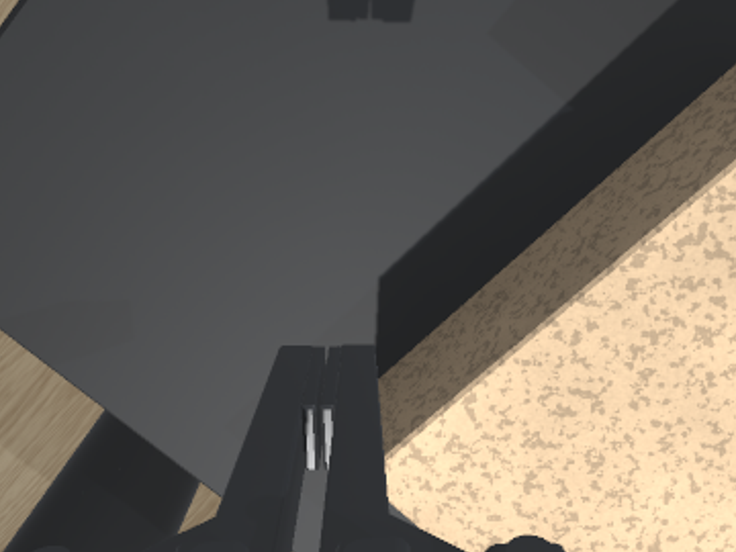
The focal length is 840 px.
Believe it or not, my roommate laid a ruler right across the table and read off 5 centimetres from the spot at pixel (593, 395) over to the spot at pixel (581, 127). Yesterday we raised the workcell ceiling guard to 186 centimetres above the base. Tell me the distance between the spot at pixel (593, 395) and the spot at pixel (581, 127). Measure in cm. 5
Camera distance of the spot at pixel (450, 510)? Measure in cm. 14.5
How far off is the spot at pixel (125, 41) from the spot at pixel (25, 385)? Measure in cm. 104.2
